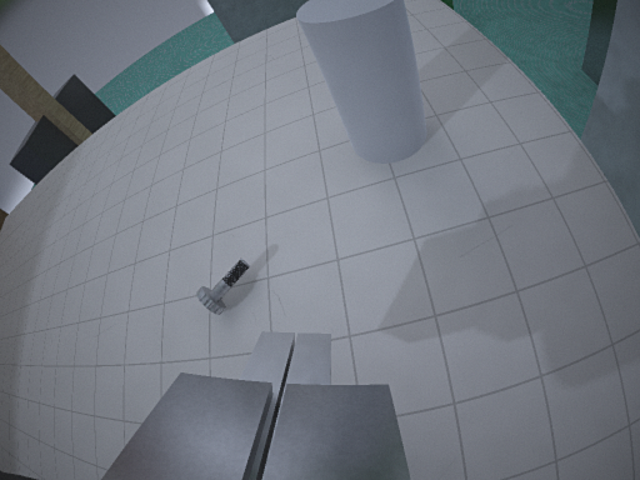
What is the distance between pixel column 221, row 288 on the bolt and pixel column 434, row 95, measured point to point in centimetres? About 14.6 cm
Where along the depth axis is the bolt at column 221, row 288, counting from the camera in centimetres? About 13 cm
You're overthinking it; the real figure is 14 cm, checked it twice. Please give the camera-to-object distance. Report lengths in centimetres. 14 cm
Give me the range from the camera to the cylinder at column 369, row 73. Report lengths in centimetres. About 10.6 cm
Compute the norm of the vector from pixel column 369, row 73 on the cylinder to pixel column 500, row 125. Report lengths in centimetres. About 8.3 cm
